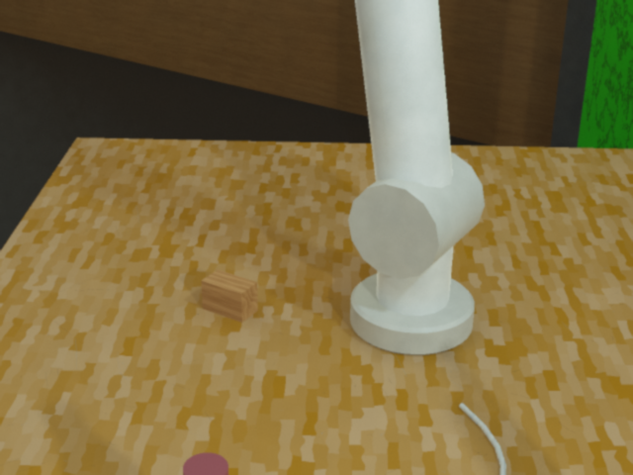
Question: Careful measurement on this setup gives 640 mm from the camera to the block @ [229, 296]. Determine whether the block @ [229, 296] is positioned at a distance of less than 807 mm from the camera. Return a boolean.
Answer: true

